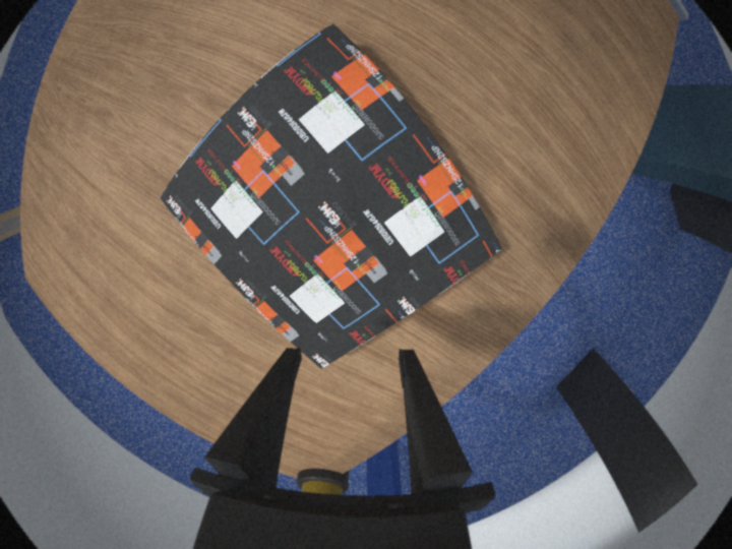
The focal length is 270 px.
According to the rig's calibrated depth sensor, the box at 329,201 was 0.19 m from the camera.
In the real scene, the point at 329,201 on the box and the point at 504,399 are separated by 2.067 m, point to point.
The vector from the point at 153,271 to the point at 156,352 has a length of 0.143 m.
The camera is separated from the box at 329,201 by 0.19 m.
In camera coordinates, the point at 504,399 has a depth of 1.658 m.
